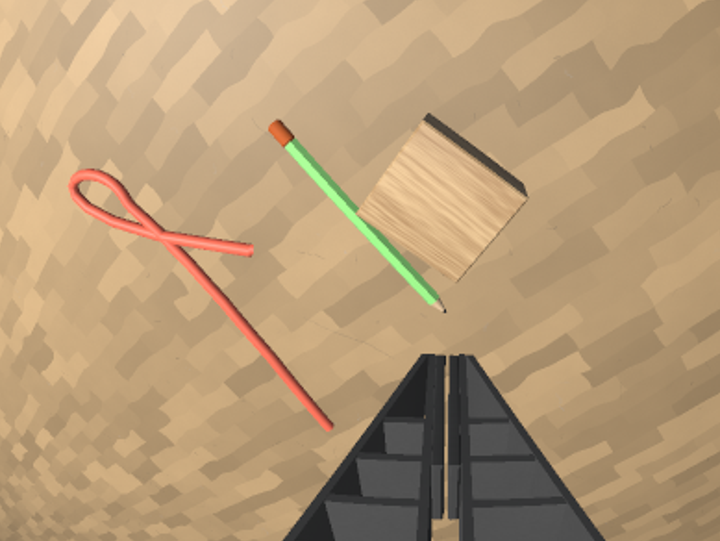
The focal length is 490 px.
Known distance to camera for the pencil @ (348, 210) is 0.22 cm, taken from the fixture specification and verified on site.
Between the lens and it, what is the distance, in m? It looks closer to 0.216 meters, so I'd double-check that 0.22 cm.
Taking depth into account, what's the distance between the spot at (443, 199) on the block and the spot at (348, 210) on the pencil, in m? approximately 0.048 meters
